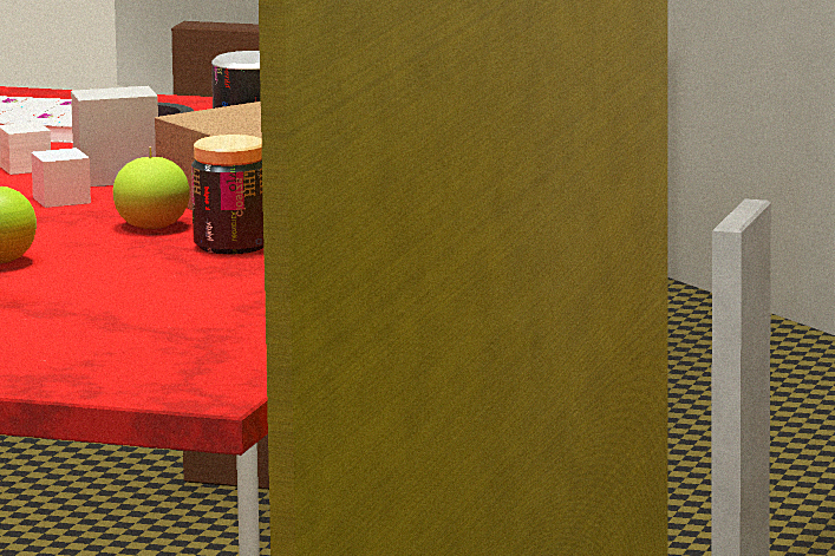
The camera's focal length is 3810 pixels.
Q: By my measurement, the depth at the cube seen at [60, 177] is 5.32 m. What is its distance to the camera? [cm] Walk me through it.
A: Depth = 532.0 cm (as stated)
Answer: 532.0 cm
